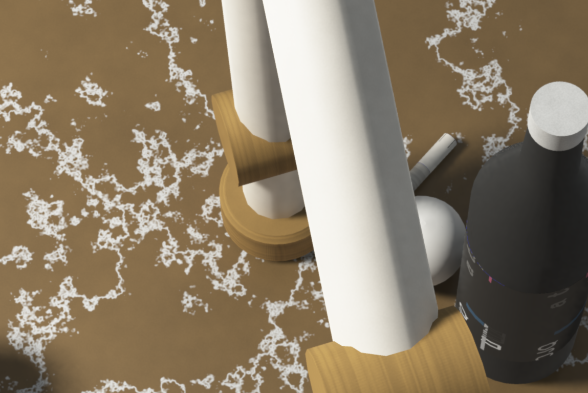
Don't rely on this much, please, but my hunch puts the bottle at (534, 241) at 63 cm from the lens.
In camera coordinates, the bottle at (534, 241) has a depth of 116.3 cm.
